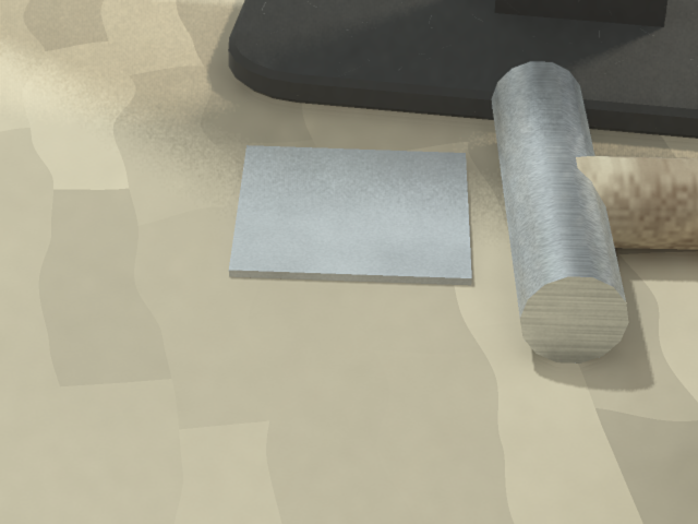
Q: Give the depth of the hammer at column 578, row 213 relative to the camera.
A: 47 cm
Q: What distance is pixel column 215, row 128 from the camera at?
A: 55 cm
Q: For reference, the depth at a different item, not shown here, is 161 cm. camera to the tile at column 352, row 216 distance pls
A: 51 cm
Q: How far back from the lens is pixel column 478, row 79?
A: 56 cm
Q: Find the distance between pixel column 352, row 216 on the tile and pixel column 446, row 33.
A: 10 cm
